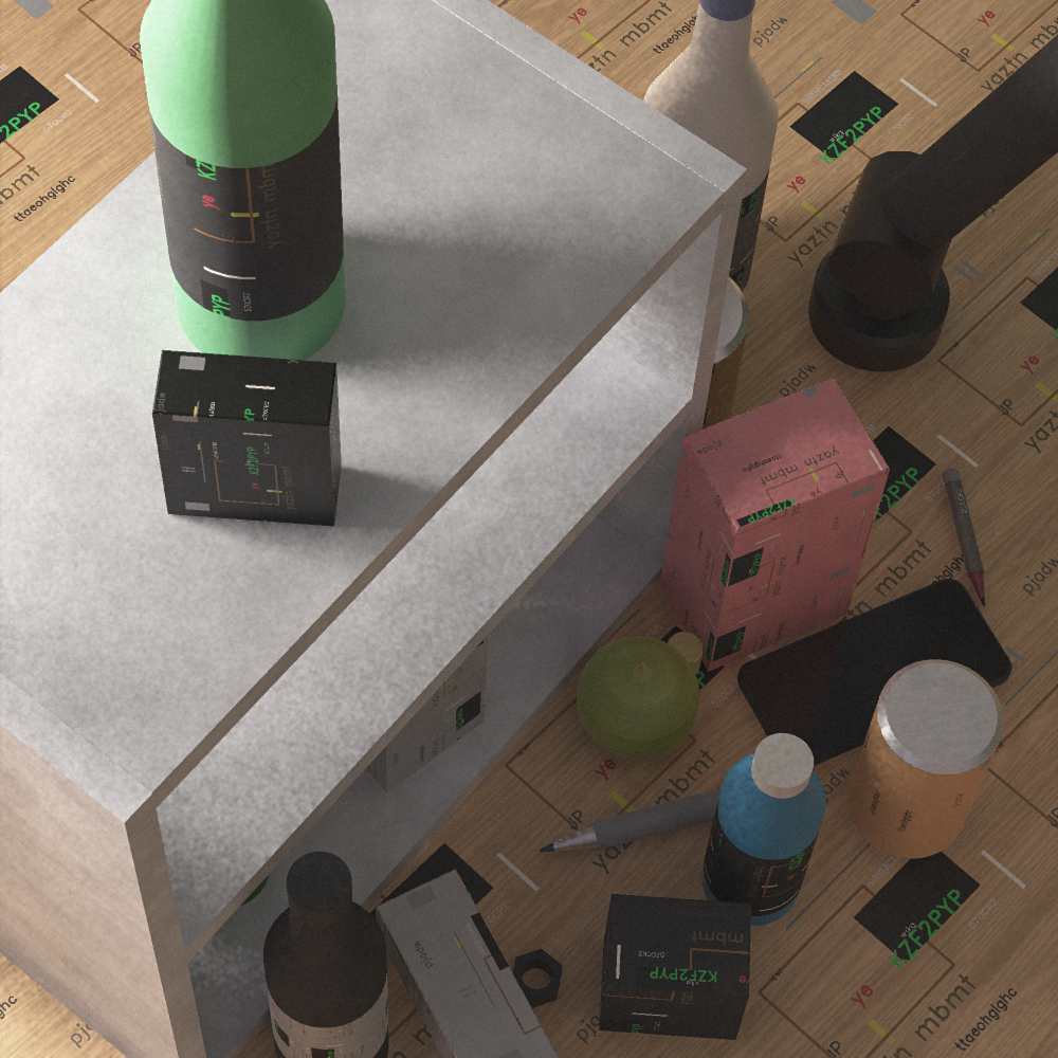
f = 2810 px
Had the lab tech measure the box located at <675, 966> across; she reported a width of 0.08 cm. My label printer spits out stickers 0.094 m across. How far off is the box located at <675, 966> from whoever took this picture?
1.44 m
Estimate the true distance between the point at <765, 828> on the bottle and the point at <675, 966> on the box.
0.09 m
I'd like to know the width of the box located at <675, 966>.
That 0.08 cm doesn't fit this picture. I'd estimate 0.08 m.
